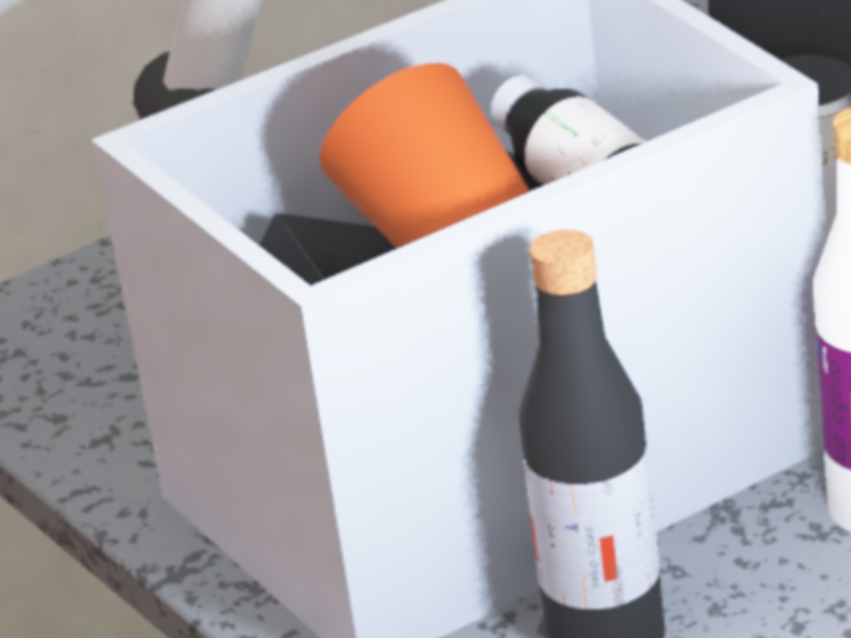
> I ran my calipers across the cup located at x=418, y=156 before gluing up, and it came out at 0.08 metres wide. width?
0.08 metres
